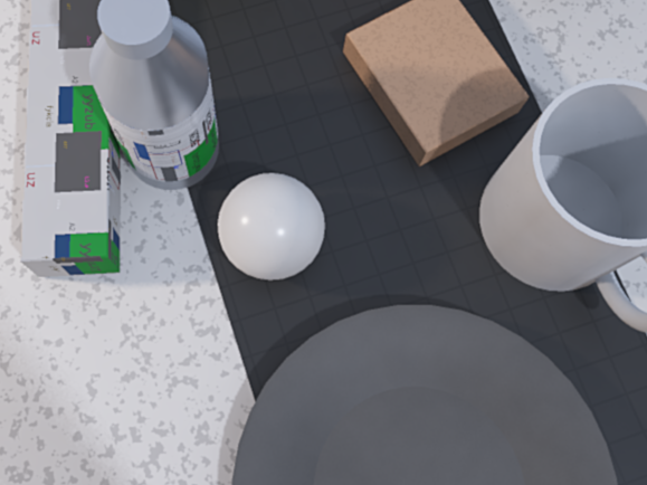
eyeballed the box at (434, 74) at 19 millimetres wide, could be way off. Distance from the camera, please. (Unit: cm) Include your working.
Real size ≈ 7.3 cm
Edge pixels: (380, 107), (485, 38)
Size in pixels = √((485 − 380)² + (107 − 38)²) = 126 px
Focal length ≈ 820 px
Depth = focal length × real size / size in pixels = 820 × 7.3 / 126 = 47.5 cm
